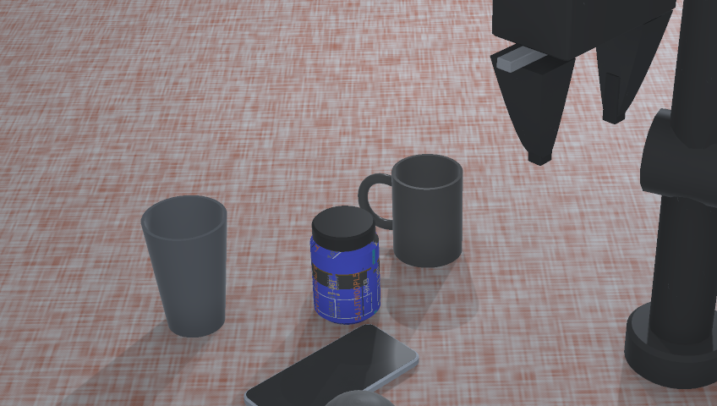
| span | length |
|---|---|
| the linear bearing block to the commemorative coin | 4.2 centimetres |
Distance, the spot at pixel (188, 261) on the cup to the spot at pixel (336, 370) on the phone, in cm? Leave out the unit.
15.6

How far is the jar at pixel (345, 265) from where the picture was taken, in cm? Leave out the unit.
114.1

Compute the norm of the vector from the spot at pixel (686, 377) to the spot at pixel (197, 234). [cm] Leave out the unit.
44.2

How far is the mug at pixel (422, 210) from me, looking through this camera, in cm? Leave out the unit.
122.1

